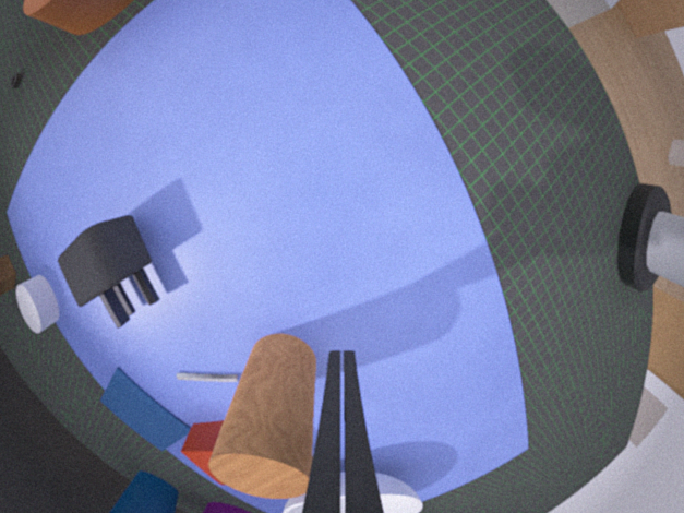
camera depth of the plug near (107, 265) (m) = 0.08
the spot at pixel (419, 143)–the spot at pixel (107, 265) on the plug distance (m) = 0.142
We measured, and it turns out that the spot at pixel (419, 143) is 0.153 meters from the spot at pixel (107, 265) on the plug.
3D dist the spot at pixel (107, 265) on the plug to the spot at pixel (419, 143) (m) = 0.153
